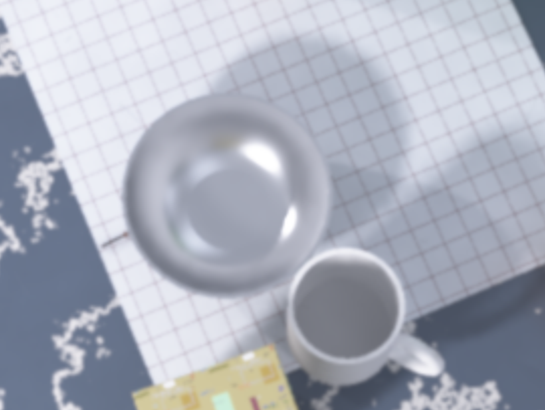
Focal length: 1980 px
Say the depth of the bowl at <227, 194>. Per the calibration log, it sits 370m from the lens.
That 370m doesn't fit this picture. I'd estimate 1.4m.
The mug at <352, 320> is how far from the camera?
1.38m.
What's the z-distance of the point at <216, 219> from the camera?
1.39m.
